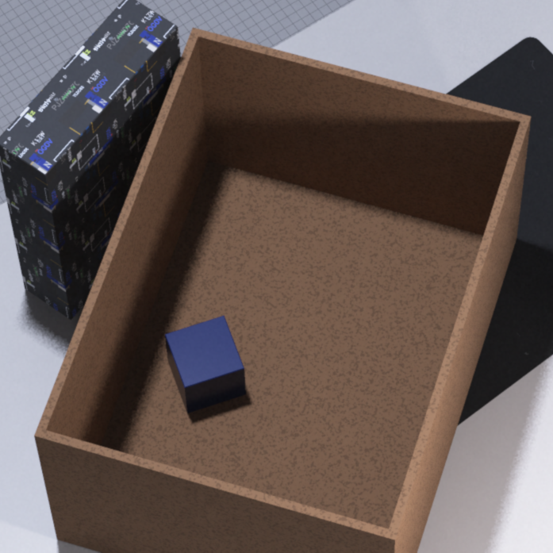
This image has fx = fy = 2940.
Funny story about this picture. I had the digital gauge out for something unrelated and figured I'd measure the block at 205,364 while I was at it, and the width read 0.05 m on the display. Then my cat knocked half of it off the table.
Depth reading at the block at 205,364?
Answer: 2.15 m
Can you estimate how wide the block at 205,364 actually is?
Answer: 0.05 m
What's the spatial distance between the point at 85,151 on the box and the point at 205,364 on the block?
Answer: 0.2 m
